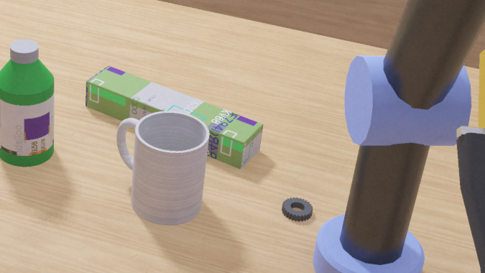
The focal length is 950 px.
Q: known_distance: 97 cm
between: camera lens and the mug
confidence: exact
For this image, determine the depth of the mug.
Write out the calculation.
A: Depth = 97.0 cm, as given
Answer: 97.0 cm
